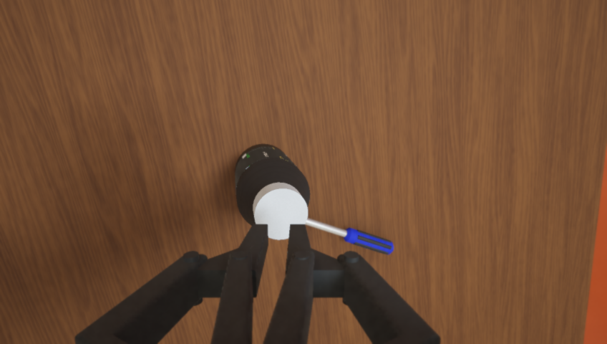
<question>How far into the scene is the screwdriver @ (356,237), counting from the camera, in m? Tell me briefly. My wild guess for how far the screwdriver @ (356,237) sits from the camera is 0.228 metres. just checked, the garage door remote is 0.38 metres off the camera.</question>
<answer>Approximately 0.301 metres.</answer>
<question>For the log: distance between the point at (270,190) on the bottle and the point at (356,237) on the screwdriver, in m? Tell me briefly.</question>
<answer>I'd say 0.148 metres.</answer>
